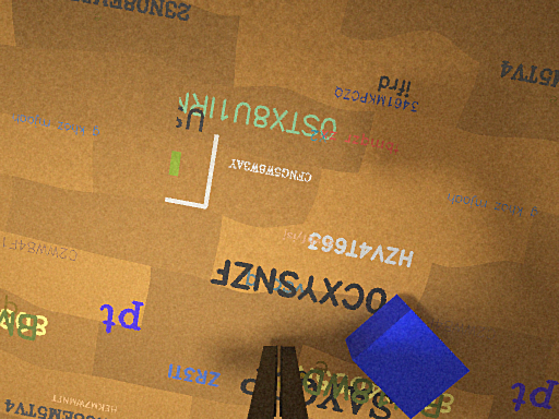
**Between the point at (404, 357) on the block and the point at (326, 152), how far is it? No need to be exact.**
About 9 cm, straight-line.

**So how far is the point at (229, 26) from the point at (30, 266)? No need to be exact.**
About 14 cm, straight-line.

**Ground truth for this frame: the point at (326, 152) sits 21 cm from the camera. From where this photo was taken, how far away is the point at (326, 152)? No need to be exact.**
From what you told me, 21 cm.

